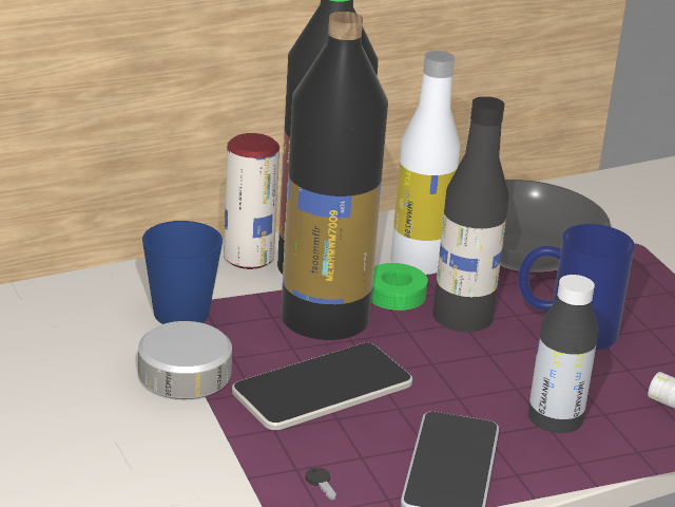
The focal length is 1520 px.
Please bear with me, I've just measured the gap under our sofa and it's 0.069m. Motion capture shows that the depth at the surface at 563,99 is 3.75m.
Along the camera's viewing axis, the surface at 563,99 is 3.75m out.
